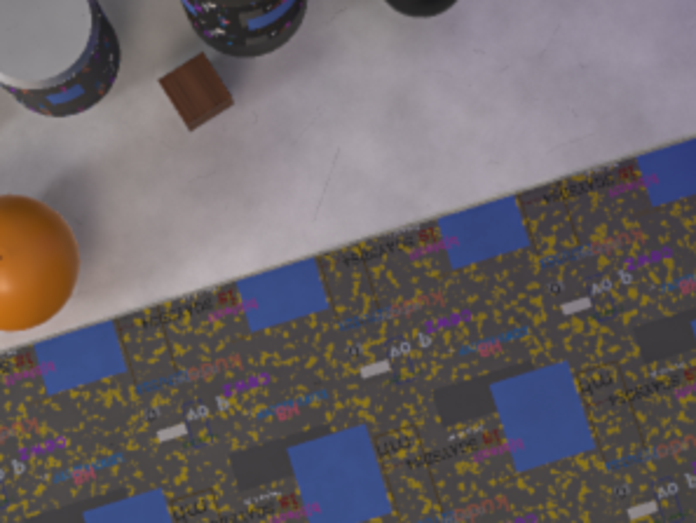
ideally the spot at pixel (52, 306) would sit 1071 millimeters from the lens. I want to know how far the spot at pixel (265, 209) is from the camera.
The camera sees the spot at pixel (265, 209) at a depth of 1178 millimeters.
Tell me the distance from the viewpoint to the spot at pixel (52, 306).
The z-distance from the camera to the spot at pixel (52, 306) is 1121 millimeters.
